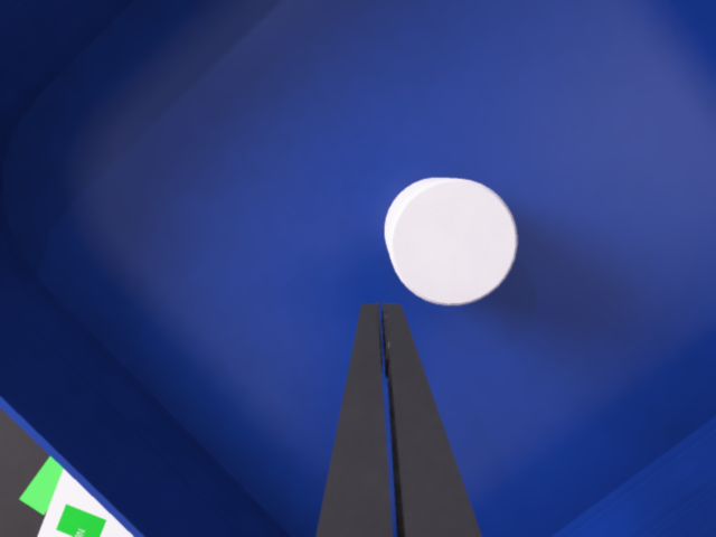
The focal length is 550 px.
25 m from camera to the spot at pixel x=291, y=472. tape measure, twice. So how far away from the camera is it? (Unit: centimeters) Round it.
It looks closer to 25 cm, so I'd double-check that 25 m.
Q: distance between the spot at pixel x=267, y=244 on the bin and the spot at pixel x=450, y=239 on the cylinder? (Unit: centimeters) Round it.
8 cm
